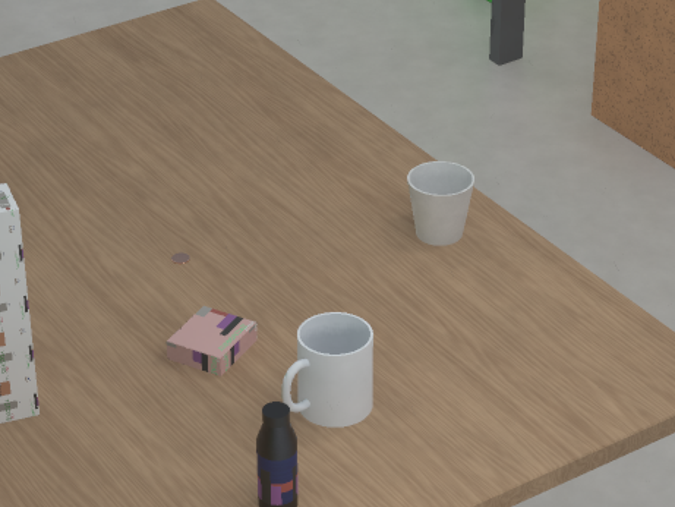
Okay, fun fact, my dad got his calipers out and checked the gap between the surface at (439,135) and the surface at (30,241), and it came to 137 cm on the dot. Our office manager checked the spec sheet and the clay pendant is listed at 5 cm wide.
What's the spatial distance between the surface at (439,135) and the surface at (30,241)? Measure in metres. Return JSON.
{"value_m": 1.37}
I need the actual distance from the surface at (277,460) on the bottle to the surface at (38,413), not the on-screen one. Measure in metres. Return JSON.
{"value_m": 0.27}
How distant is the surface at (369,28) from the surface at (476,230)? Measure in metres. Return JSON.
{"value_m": 1.62}
